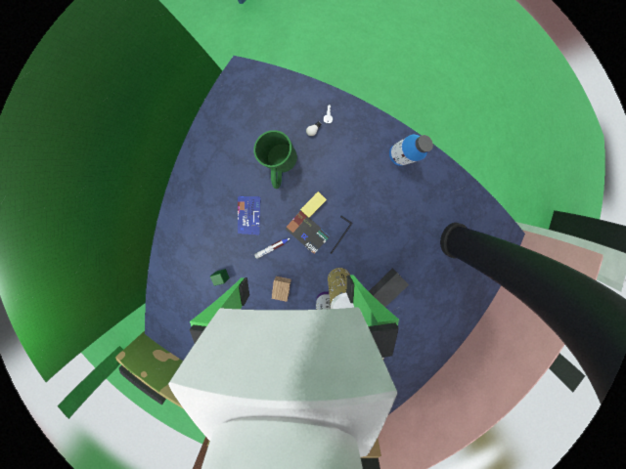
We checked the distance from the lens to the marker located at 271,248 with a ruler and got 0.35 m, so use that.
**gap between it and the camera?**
0.35 m from the camera.

